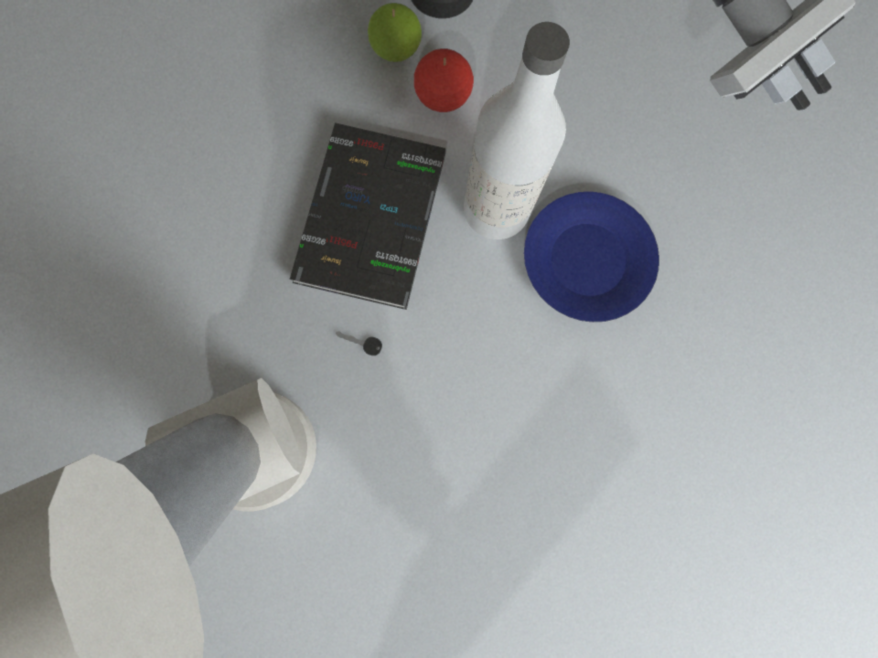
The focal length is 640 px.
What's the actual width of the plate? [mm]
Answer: 150
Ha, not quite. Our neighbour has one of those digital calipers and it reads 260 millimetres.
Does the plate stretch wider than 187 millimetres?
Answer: Yes.
